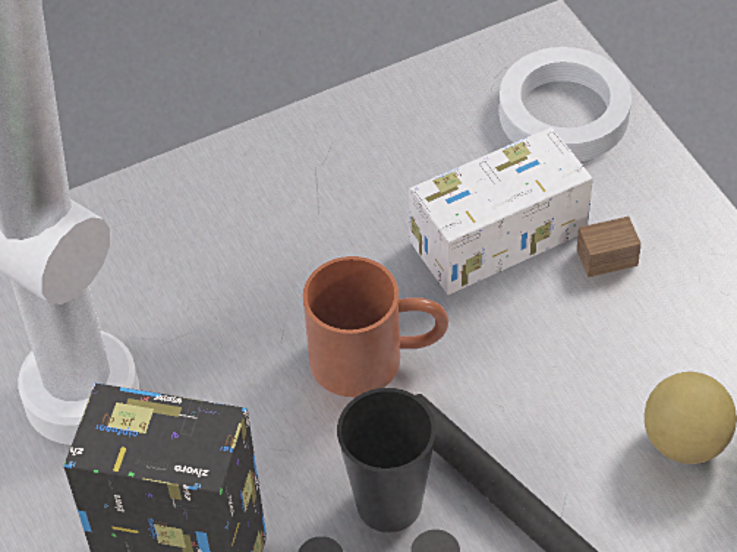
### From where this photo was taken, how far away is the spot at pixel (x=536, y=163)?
1391mm

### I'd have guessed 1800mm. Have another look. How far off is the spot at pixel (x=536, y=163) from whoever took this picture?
1391mm

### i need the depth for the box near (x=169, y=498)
1126mm

